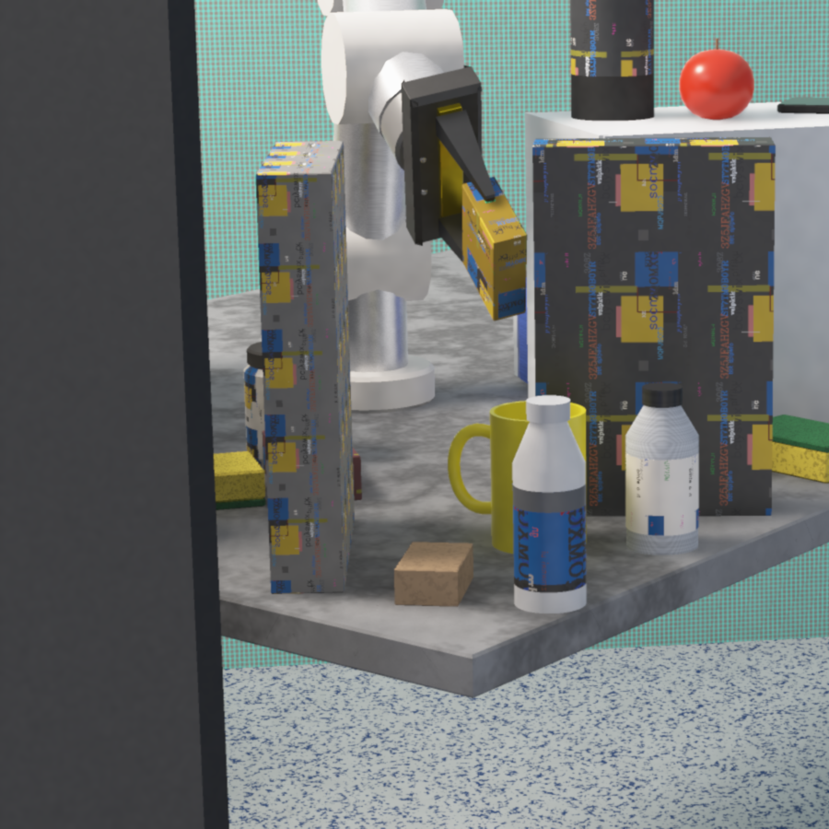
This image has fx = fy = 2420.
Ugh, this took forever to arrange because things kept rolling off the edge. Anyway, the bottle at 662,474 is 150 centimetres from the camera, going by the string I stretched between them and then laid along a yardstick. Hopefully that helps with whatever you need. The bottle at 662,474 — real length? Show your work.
Distance from the camera = 150.0 cm (from the question)
Endpoints: (662, 382), (662, 554)
Size in pixels = 554 - 382 = 172 px
Physical size = distance from the camera × size in pixels / focal length = 150.0 × 172 / 2420 = 10.7 cm
